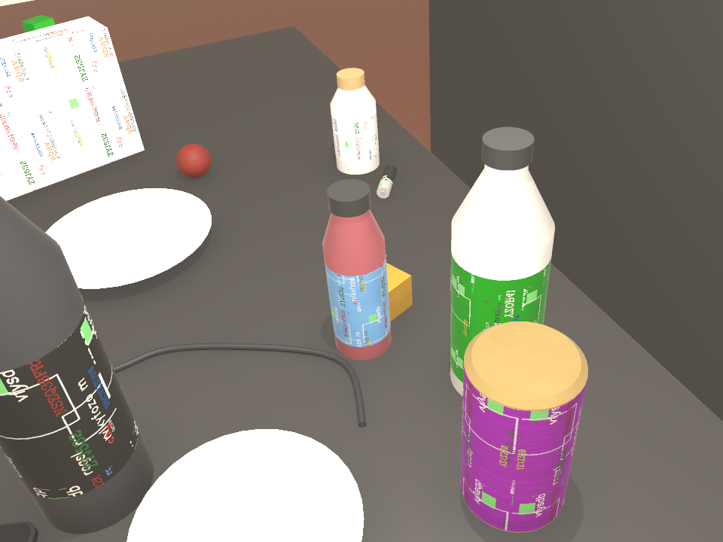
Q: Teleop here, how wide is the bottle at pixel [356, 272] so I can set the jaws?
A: That'd be about 4.5 cm.
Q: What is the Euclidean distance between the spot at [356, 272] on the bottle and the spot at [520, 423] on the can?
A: Just about 18 cm.
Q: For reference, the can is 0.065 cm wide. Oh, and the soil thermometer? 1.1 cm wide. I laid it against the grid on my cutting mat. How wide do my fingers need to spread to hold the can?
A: 0.065 cm can't be right. It looks like about 6.3 cm.
